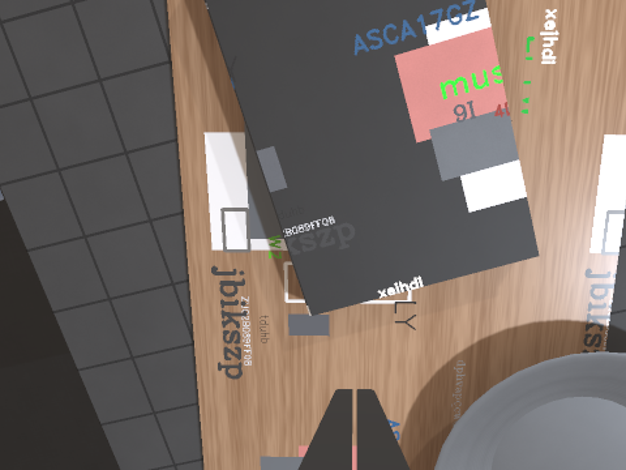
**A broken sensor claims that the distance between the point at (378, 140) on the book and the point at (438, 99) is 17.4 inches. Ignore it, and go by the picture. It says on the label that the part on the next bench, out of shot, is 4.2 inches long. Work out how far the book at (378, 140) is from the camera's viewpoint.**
11.5 inches

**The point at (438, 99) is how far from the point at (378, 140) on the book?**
1.4 inches

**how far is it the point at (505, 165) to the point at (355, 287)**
3.9 inches

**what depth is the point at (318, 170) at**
11.7 inches

